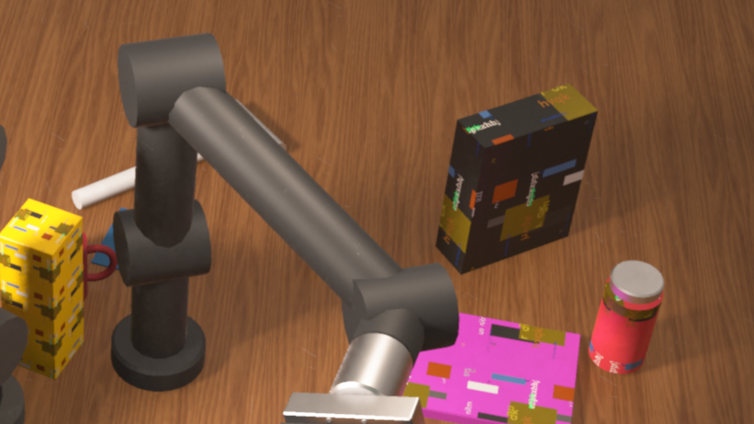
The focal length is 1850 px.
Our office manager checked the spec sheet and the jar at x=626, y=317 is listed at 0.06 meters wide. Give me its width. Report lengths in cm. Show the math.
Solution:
True size ~ 6.0 cm (your figure)
So the width is 6.0 cm.
